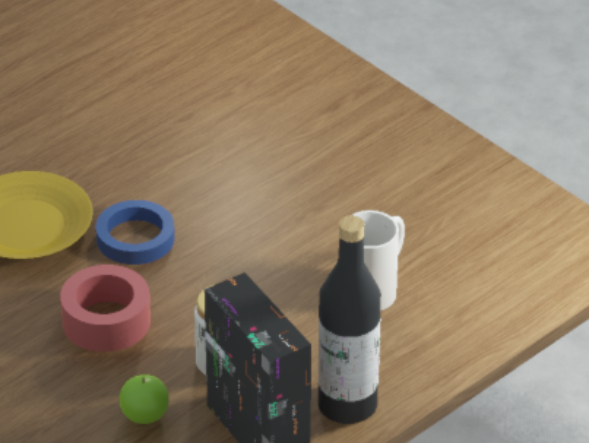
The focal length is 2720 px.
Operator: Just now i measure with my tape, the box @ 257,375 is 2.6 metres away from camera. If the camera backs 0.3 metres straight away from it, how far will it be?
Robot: 2.9 metres
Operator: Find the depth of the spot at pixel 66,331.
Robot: 2.82 metres
